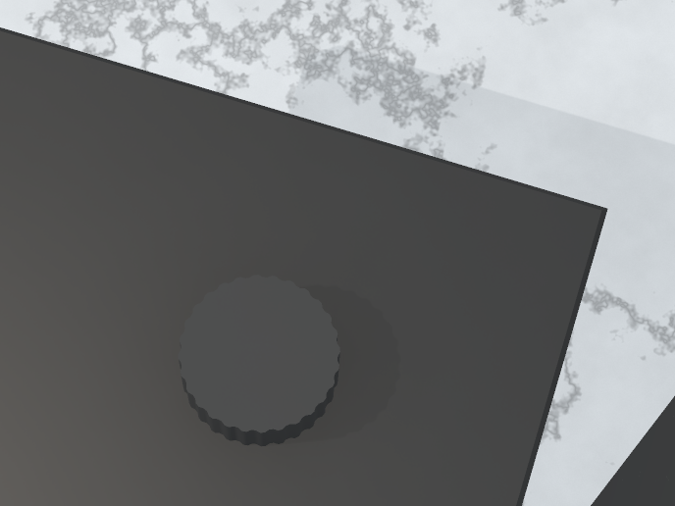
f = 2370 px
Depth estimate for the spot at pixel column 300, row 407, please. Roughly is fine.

79 centimeters

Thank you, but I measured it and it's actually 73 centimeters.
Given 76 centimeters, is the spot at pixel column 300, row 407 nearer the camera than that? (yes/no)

Yes

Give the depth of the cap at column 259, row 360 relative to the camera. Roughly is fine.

73 centimeters

